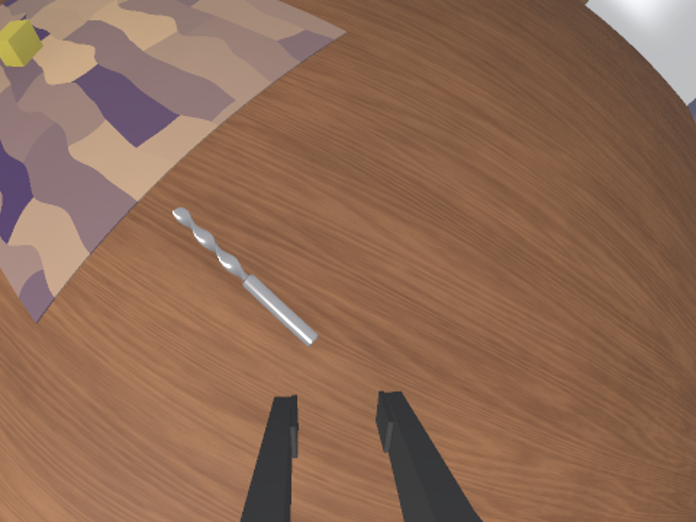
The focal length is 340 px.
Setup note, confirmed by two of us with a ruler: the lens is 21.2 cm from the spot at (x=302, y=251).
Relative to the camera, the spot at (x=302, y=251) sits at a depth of 21.2 cm.
